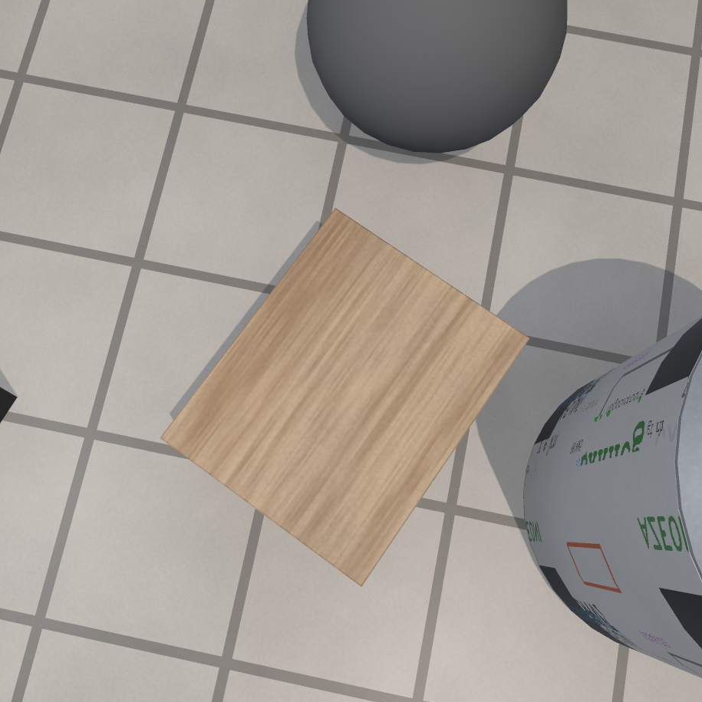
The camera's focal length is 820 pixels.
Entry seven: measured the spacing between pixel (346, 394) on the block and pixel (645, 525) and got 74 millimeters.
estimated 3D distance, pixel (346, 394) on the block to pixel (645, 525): 74 millimeters
